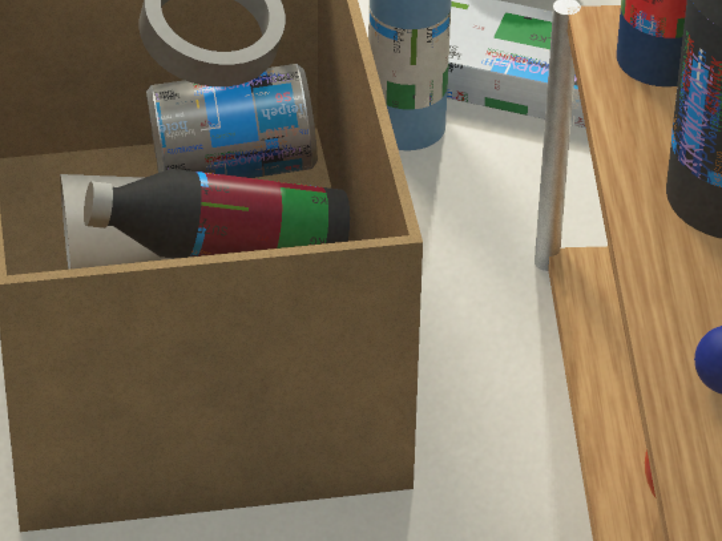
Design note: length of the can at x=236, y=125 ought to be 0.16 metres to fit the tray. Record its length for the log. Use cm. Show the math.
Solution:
Depth ~ 194.4 cm
Edges: (153, 138), (312, 115)
Span in the image = sqrt((312 - 153)**2 + (138 - 115)**2) = 161 px
Focal length ~ 2850 px
True span = depth * span in the image / focal length = 194.4 * 161 / 2850 = 11.0 cm
